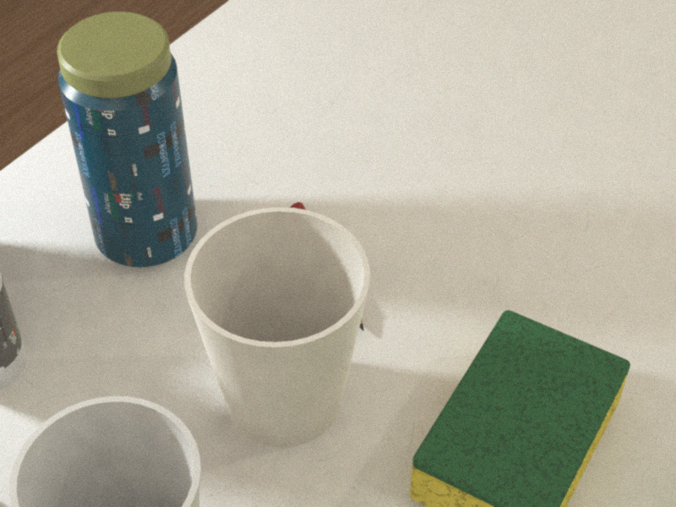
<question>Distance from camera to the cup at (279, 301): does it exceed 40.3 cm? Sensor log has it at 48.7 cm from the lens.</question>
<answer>yep</answer>
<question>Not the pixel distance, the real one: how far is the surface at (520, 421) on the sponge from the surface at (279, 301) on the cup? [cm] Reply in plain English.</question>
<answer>Straight line: 11.1 cm.</answer>
